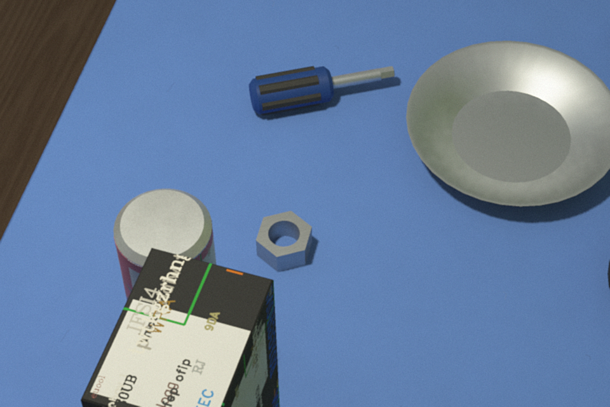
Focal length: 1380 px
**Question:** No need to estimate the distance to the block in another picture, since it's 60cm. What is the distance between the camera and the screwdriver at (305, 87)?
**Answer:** approx. 94.1cm

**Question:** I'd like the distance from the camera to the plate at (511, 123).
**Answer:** approx. 94.6cm

